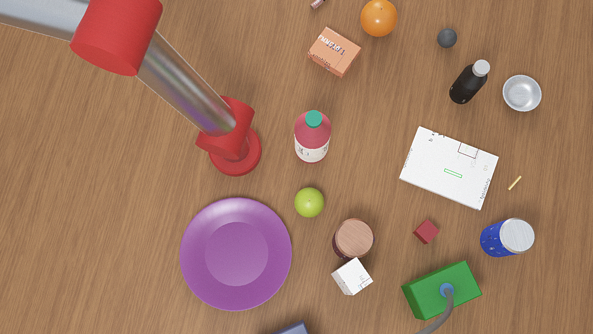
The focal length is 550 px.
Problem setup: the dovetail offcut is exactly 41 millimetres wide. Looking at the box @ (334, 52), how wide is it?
94 millimetres

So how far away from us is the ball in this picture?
1174 millimetres

